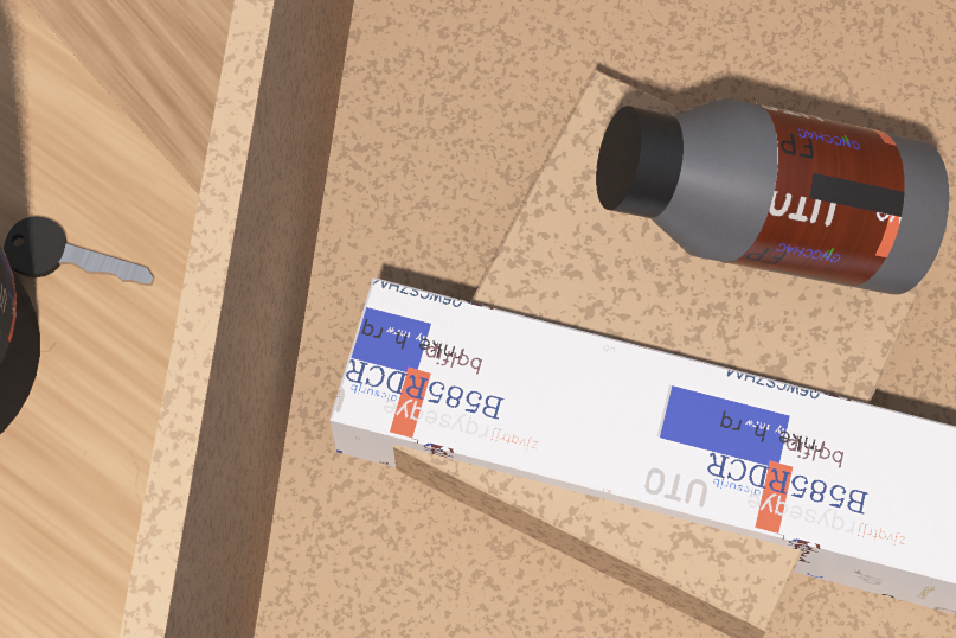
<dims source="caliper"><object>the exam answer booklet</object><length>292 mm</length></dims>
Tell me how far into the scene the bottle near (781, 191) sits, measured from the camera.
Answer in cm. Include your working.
Real span: about 10.2 cm
Edge pixels: (598, 153), (945, 225)
Span in pixels = sqrt((945 - 598)^2 + (225 - 153)^2) = 354 px
Focal length: about 2220 px
Depth = focal length * real span / span in pixels = 2220 * 10.2 / 354 = 64.0 cm
